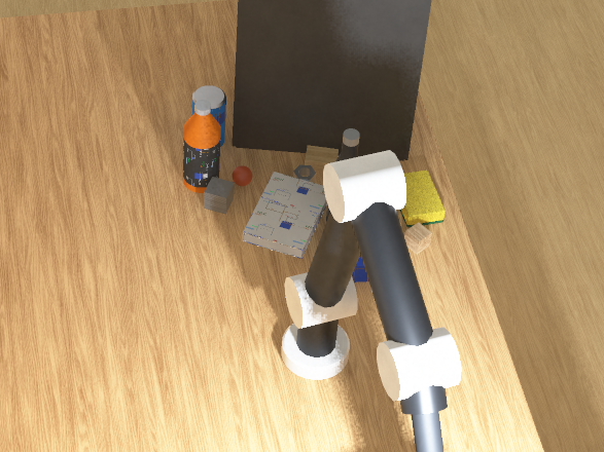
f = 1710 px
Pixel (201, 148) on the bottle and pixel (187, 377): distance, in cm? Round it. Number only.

46

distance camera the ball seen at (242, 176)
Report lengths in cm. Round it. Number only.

328

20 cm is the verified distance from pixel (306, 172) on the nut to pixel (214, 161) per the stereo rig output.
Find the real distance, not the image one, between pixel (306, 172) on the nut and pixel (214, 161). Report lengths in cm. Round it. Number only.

20

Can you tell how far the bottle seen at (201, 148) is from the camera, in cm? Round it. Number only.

325

